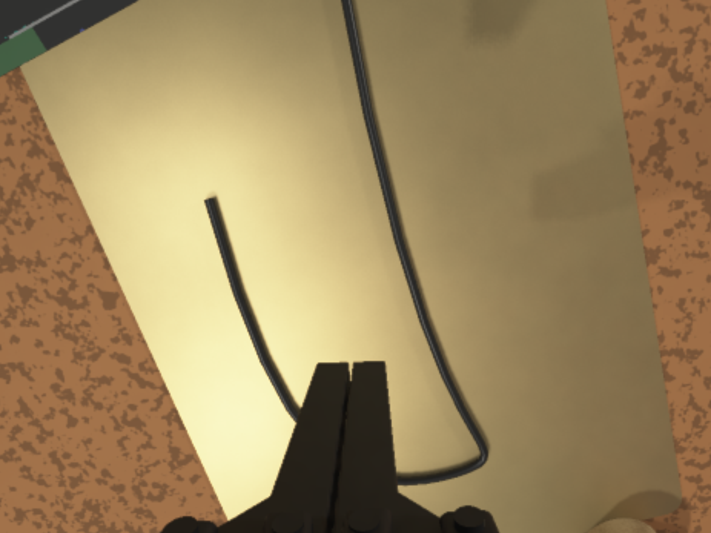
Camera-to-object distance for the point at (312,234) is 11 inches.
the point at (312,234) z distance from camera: 11 inches
